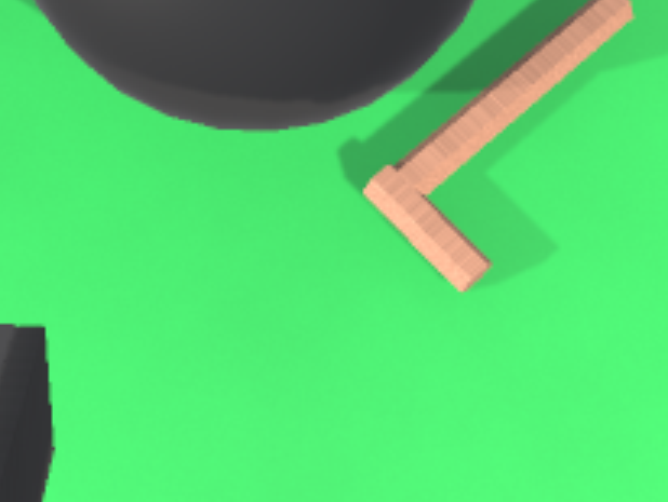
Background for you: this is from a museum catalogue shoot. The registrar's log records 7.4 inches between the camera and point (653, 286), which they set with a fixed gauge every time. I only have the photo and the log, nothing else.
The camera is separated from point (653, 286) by 7.4 inches.
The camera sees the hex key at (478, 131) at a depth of 7.4 inches.
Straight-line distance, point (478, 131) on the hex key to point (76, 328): 2.3 inches.
